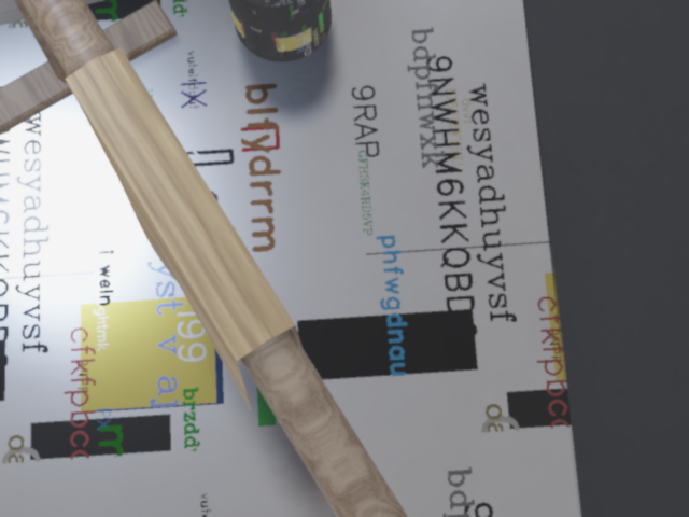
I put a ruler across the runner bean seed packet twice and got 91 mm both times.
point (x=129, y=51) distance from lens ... 1016 mm.
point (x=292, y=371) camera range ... 639 mm.
